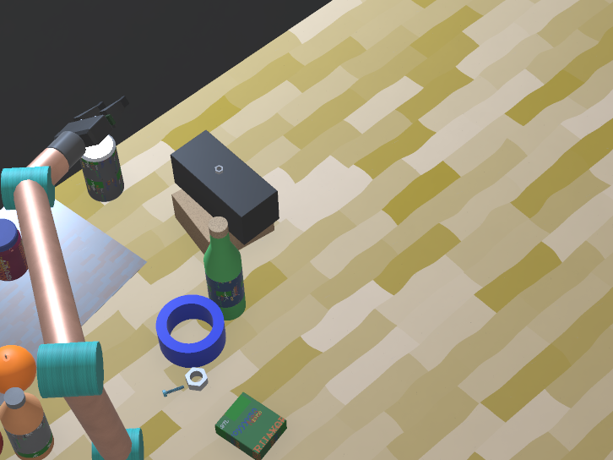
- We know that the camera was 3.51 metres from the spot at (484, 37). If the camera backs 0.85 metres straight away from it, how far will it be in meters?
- That would be 4.36 metres.
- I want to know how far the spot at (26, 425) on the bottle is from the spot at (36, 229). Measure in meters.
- It comes to 0.48 metres.
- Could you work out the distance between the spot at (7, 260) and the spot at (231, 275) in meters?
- I get 0.55 metres.
